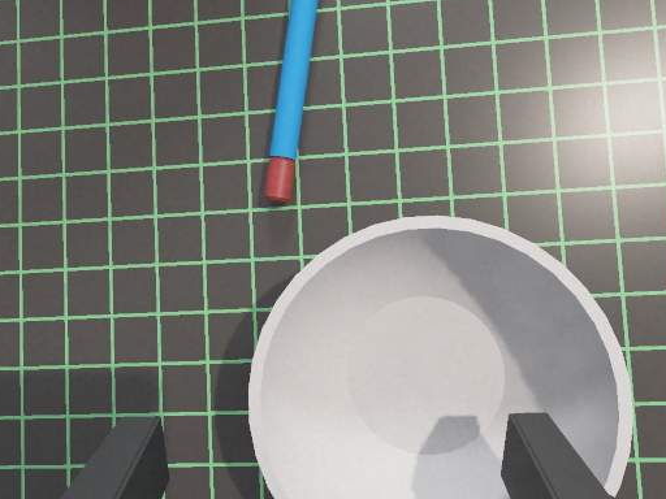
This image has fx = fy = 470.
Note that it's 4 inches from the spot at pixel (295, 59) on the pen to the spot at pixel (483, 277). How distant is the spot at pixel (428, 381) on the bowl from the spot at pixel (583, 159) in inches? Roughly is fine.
4 inches
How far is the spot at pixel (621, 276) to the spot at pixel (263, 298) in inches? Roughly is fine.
5 inches
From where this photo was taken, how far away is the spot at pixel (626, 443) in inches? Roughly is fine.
5 inches
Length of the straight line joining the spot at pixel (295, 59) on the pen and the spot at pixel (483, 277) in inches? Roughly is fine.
4 inches
